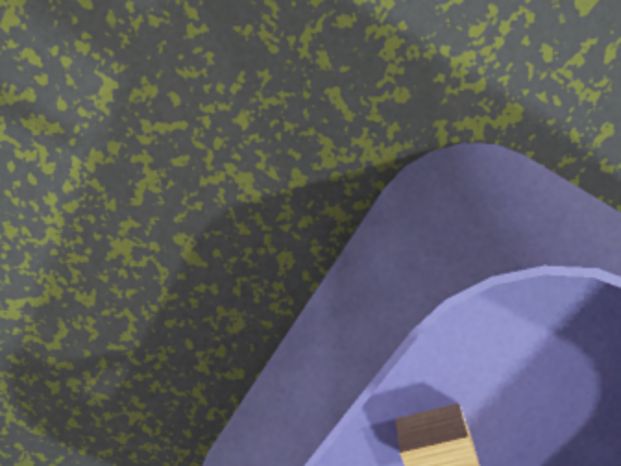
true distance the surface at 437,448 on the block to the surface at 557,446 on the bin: 6 cm
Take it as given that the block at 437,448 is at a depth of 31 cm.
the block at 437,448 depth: 31 cm
